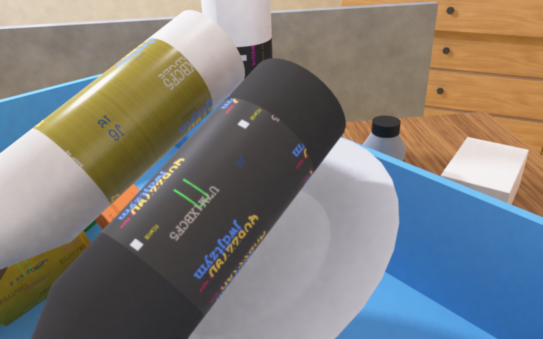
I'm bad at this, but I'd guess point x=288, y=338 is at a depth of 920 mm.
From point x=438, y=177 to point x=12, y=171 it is 305 mm.
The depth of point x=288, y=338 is 267 mm.
